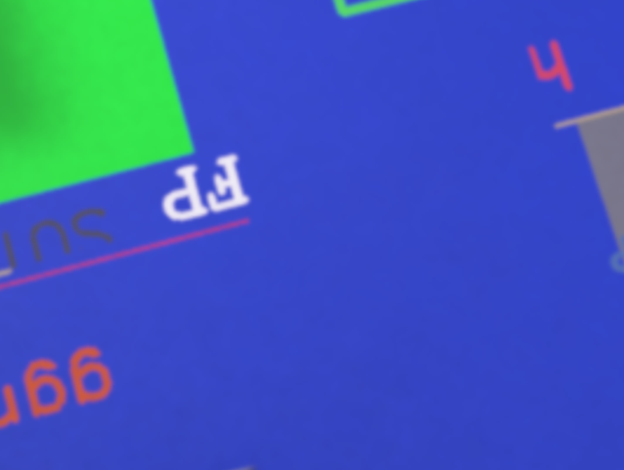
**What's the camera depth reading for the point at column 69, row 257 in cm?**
24.3 centimeters.

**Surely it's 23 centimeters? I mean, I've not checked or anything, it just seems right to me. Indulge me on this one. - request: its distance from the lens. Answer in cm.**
24.3 centimeters, roughly.

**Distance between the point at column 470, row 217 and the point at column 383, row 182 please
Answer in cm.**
1.7 centimeters

